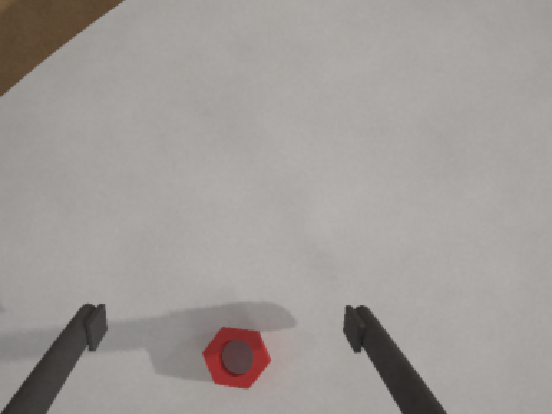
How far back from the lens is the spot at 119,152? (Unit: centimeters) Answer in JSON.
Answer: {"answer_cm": 17.4}
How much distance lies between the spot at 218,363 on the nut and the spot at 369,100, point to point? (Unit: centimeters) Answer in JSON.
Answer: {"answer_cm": 11.3}
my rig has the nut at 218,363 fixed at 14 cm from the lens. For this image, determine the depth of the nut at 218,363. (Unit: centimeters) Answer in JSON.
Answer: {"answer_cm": 14}
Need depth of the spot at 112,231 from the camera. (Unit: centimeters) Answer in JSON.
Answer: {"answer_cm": 16.4}
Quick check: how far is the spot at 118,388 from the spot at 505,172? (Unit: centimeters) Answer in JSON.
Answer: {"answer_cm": 16.7}
